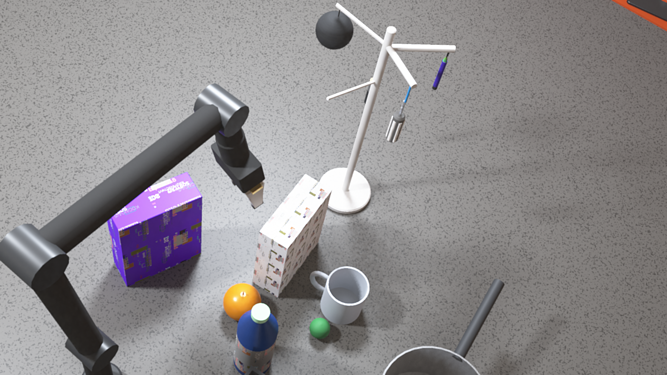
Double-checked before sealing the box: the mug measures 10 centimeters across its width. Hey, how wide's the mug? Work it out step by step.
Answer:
Real span = 10.0 cm (your figure)
No estimate is needed, so the answer is 10.0 cm.
